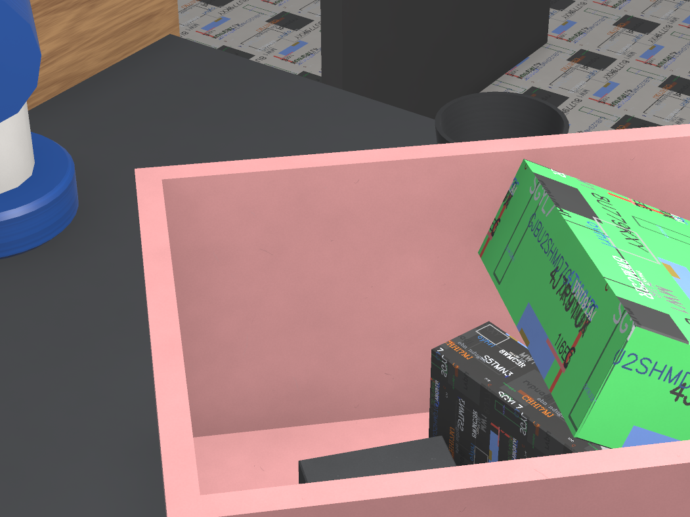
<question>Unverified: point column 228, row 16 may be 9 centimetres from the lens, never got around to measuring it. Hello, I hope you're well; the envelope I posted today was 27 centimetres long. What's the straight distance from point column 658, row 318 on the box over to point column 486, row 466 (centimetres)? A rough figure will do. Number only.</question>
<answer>11</answer>
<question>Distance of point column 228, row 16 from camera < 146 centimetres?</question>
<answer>Nope.</answer>
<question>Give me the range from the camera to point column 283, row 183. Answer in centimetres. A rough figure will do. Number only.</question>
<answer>79</answer>
